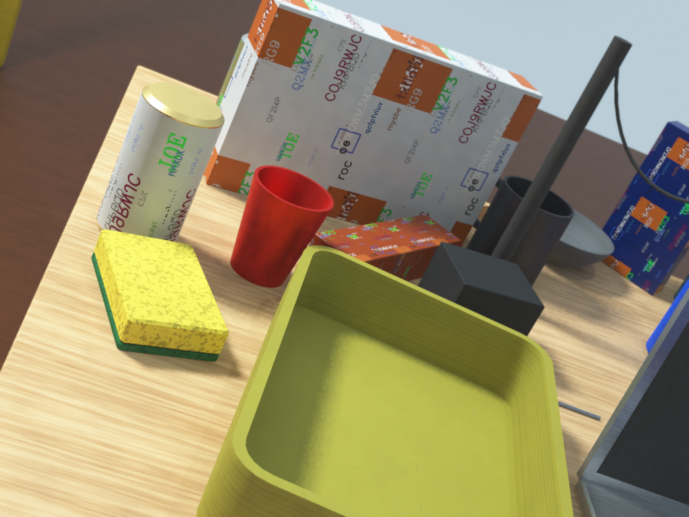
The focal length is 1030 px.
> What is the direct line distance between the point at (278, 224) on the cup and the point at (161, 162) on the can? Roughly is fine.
10cm
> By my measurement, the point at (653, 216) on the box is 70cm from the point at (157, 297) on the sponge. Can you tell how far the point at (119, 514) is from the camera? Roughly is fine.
56cm
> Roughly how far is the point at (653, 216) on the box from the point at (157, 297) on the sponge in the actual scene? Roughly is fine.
70cm
